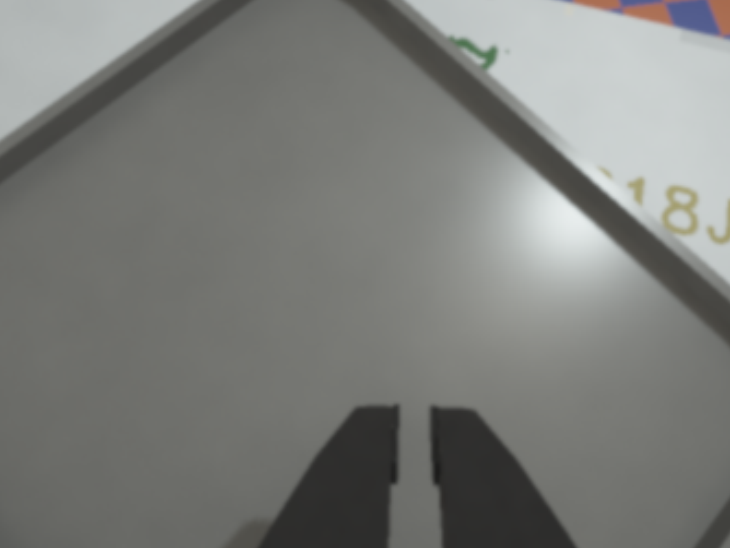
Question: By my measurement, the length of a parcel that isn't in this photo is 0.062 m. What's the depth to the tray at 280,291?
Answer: 0.185 m.

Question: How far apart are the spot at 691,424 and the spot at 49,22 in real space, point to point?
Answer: 0.247 m.

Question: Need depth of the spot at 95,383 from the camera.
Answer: 0.179 m.

